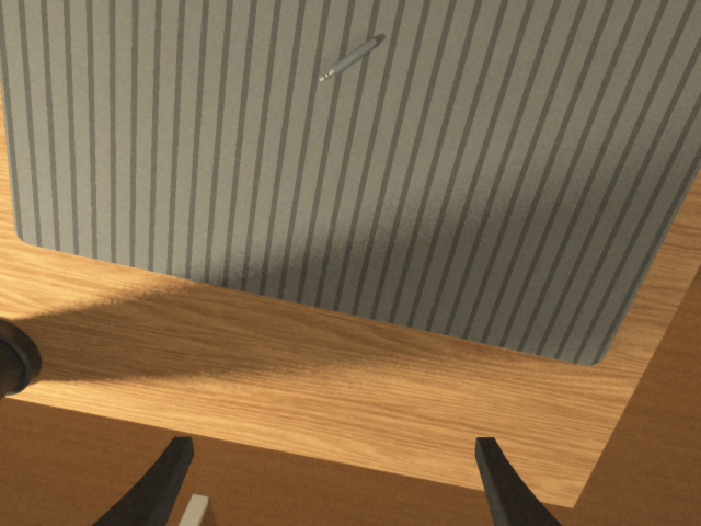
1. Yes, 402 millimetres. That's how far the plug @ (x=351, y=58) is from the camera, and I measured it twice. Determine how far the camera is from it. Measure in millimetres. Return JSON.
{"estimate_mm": 402}
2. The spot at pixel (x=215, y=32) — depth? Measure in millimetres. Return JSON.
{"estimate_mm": 410}
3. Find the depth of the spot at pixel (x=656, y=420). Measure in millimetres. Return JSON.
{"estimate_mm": 1493}
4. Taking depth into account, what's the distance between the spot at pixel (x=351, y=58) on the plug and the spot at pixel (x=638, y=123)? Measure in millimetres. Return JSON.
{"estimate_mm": 240}
